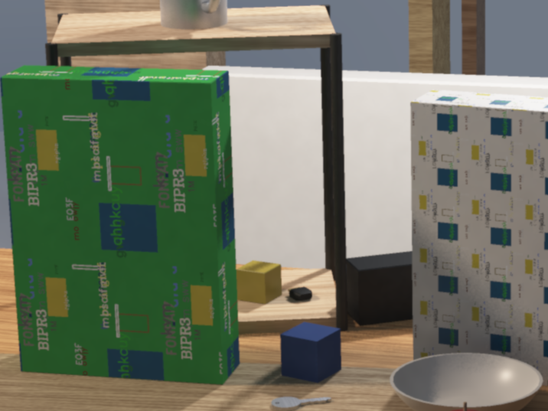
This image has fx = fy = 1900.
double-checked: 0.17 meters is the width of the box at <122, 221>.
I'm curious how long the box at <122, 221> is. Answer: ~0.24 meters.
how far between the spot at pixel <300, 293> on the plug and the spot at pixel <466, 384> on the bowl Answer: ~0.23 meters.
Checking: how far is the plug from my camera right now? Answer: ~1.6 meters.
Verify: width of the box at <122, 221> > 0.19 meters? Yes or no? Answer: No.
